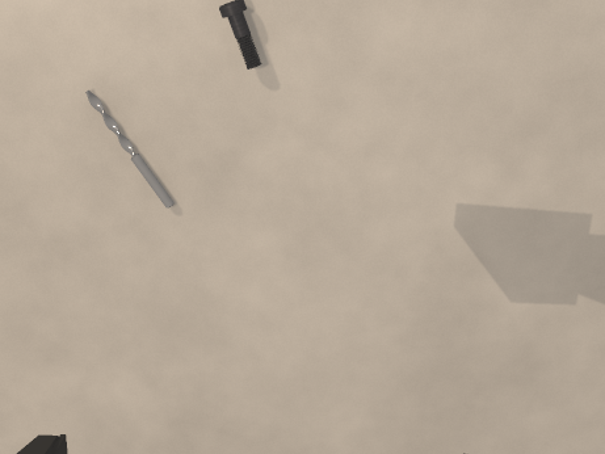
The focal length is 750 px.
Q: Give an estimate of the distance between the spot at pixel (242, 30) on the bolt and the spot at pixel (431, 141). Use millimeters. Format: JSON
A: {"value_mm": 109}
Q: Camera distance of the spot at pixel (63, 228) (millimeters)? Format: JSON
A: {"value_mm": 401}
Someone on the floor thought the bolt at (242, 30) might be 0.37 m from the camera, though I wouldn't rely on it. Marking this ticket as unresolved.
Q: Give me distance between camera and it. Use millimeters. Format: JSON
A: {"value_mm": 352}
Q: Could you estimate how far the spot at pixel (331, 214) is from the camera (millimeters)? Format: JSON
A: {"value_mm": 396}
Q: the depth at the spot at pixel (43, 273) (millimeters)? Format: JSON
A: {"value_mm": 411}
